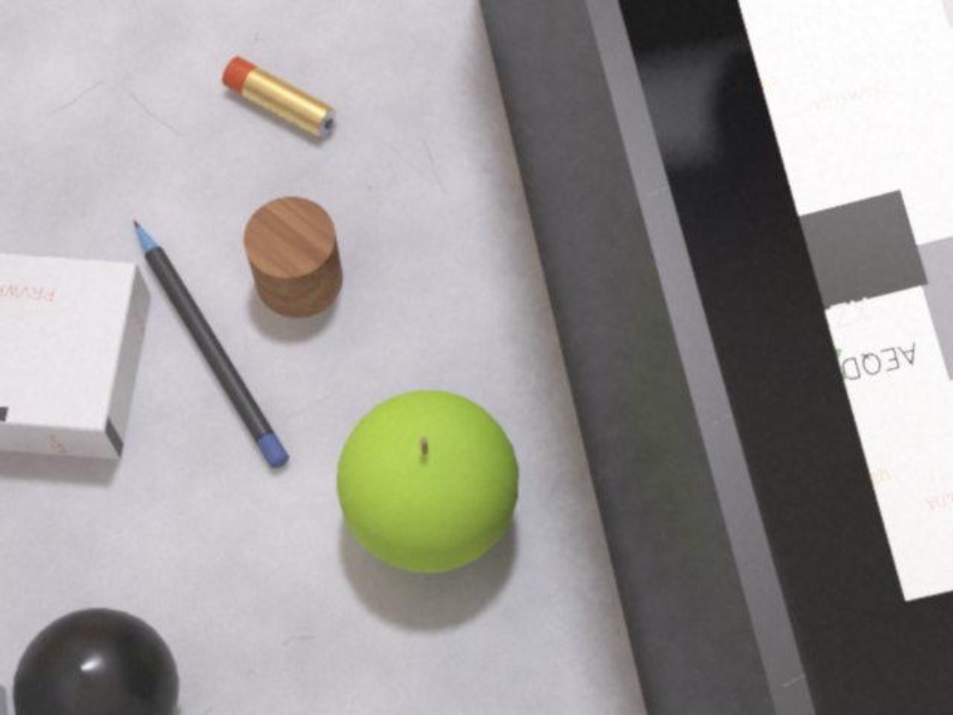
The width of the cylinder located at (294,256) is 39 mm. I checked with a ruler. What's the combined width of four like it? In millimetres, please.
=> 156 mm.
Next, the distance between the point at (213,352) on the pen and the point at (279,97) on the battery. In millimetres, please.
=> 135 mm.
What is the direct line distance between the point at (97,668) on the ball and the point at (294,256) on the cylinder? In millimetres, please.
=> 202 mm.
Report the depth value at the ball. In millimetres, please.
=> 630 mm.
